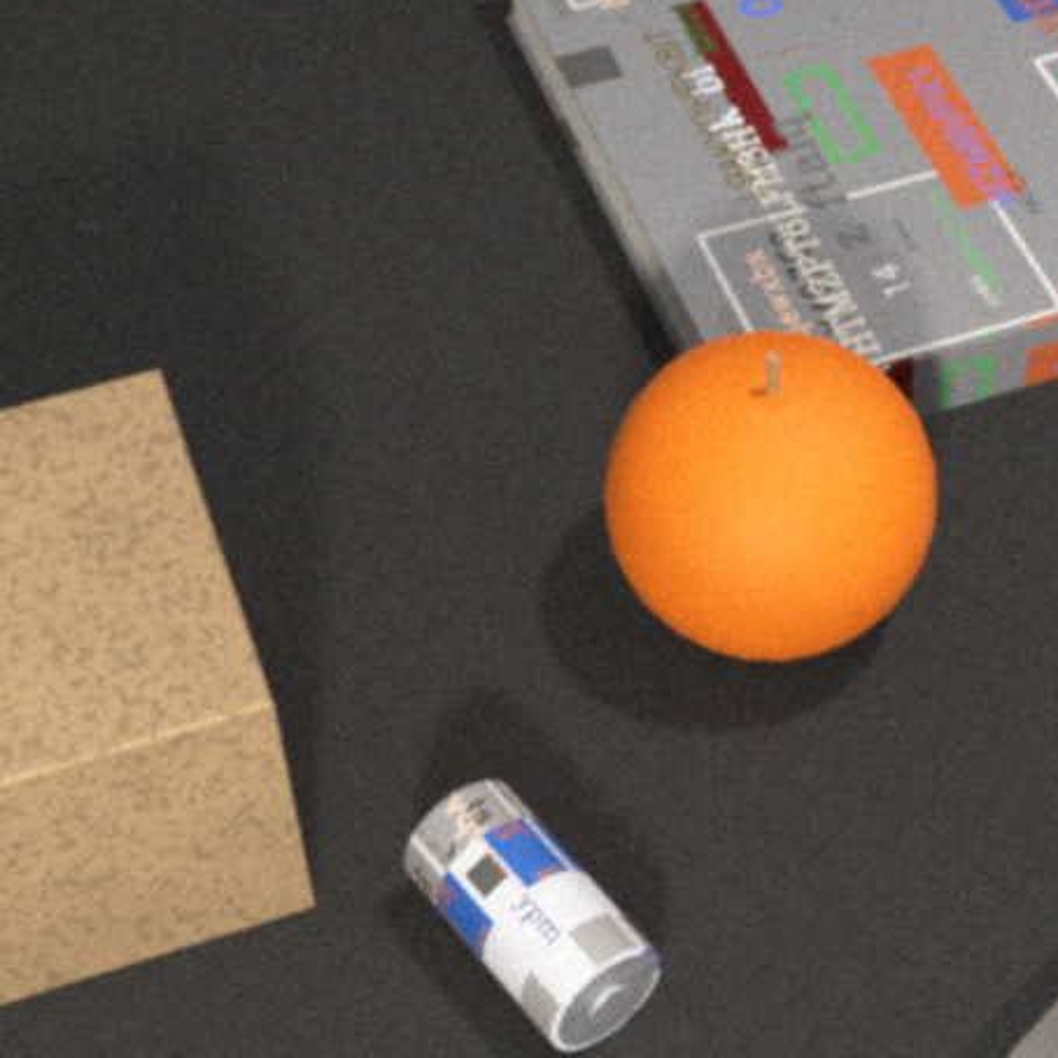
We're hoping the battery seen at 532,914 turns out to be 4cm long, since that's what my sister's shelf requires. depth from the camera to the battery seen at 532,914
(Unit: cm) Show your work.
Actual size ≈ 5.5 cm
Edge pixels: (436, 810), (624, 1020)
Apparent size = sqrt((624 - 436)^2 + (1020 - 810)^2) = 282 px
Focal length ≈ 2820 px
Distance = focal length * actual size / apparent size = 2820 * 5.5 / 282 = 55.0 cm
